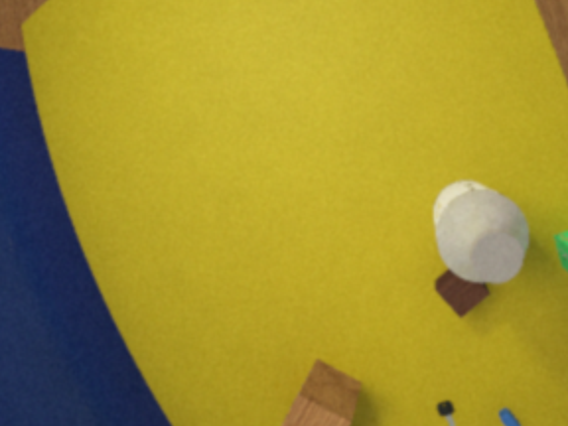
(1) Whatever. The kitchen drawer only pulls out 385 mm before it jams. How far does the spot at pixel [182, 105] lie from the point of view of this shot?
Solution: About 509 mm
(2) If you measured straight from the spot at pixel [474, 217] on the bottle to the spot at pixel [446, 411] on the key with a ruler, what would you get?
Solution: About 304 mm
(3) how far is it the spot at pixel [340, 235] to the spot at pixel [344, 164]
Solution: About 74 mm
